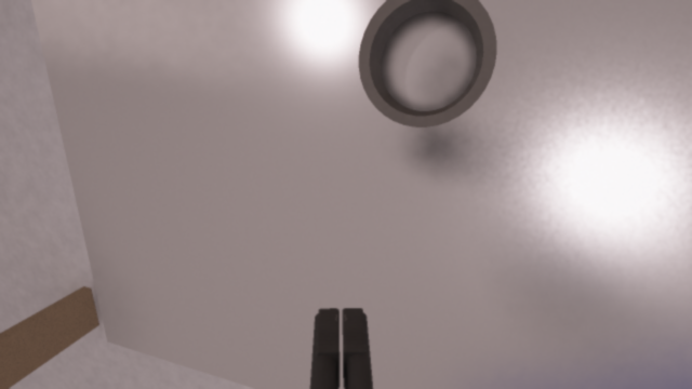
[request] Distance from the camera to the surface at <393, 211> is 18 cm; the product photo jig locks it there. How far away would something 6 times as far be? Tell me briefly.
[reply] It works out to 108 cm.
